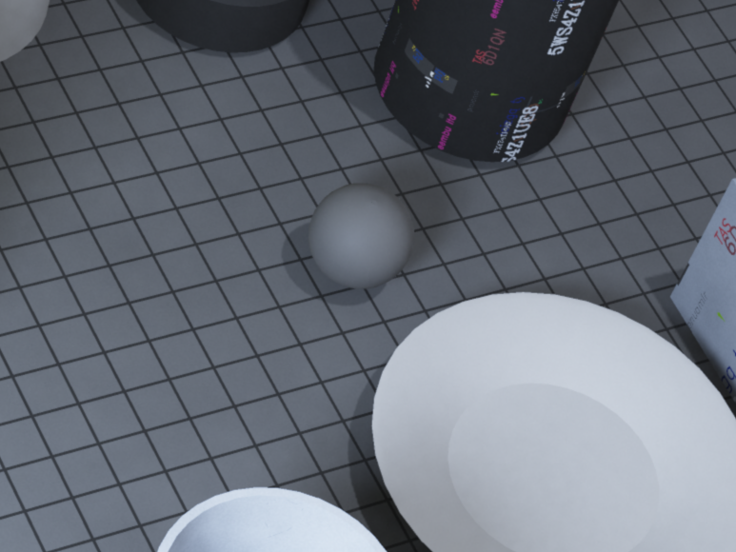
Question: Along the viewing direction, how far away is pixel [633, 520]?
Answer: Somewhere near 105.4 cm.

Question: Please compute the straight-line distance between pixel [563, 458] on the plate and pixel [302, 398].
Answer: I get 9.9 cm.

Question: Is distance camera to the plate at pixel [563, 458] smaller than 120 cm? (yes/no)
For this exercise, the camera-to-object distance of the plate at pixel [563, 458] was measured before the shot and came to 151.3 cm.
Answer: no

